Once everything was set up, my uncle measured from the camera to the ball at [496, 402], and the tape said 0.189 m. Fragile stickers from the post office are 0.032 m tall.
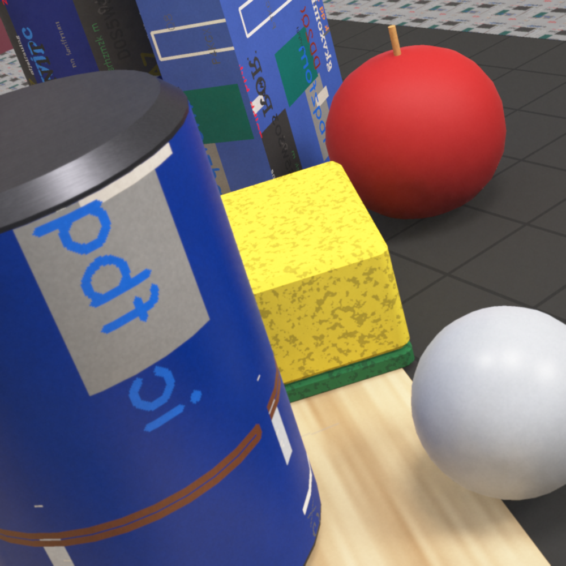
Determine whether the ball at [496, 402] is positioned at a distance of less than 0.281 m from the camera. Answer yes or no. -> yes
